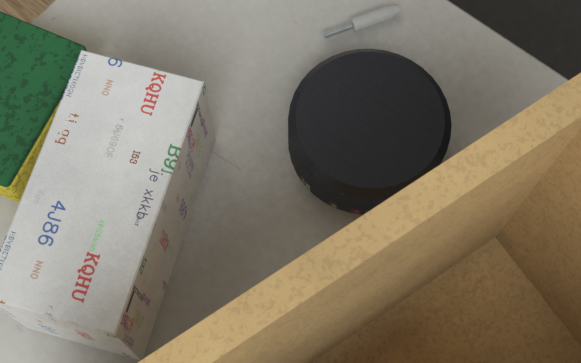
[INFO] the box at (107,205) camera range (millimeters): 403
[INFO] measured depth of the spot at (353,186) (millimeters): 448
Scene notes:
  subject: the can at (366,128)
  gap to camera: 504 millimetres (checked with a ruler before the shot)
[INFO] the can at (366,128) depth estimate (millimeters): 504
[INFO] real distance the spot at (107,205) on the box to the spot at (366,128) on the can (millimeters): 153
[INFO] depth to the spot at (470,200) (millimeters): 355
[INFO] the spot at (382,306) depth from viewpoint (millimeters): 473
